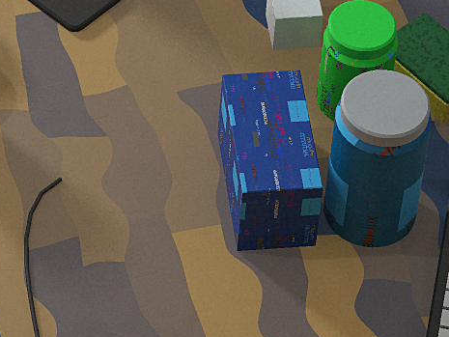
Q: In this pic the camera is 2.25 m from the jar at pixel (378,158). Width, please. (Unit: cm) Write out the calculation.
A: Depth: about 225.0 cm (given)
Edge pixels: (331, 152), (424, 164)
Size in pixels = sqrt((424 - 331)^2 + (164 - 152)^2) = 94 px
Focal length: about 2820 px
Physical size = depth * size in pixels / focal length = 225.0 * 94 / 2820 = 7.5 cm
